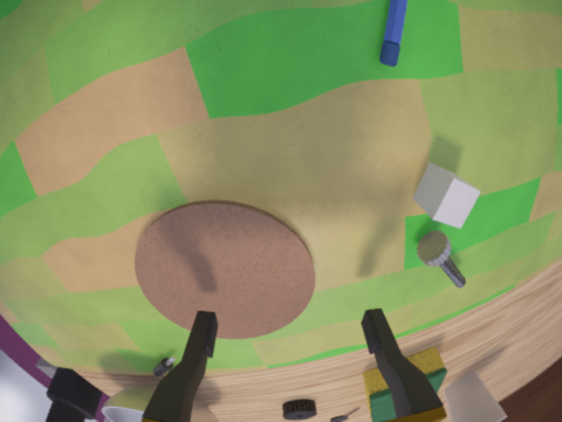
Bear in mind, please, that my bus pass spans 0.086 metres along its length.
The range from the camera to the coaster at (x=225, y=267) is 0.13 metres.
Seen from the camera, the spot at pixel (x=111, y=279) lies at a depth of 0.137 metres.
